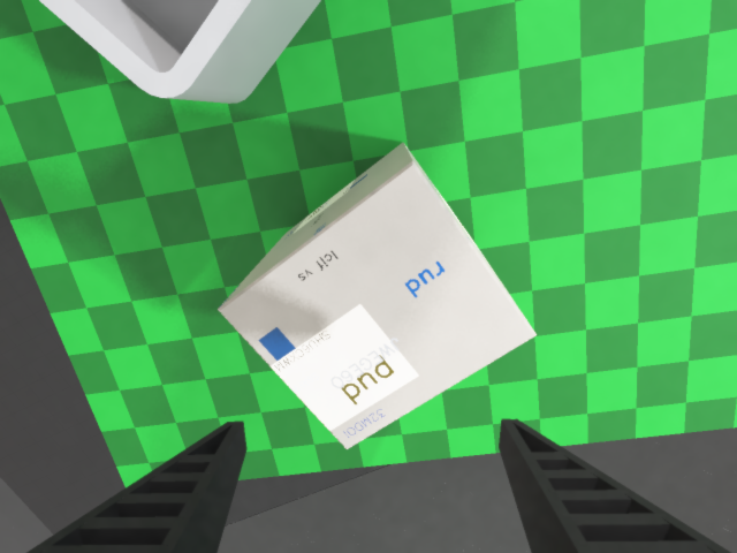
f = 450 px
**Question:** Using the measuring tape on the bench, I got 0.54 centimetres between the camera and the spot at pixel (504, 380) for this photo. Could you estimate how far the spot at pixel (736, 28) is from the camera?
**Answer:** around 19 centimetres

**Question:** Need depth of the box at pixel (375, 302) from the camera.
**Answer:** around 13.3 centimetres

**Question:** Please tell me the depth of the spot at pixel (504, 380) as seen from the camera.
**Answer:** Roughly 25 centimetres. The 0.54 centimetres figure must have the wrong number or unit.

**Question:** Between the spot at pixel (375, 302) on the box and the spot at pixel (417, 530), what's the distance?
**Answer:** around 118.7 centimetres

